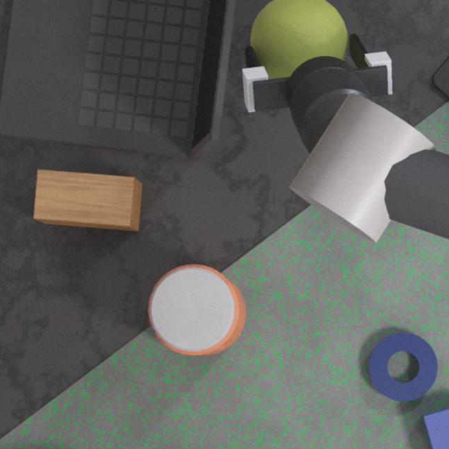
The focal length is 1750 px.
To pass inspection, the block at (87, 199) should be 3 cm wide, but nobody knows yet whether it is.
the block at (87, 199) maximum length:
10 cm
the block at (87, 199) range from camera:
172 cm
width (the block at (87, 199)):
5 cm
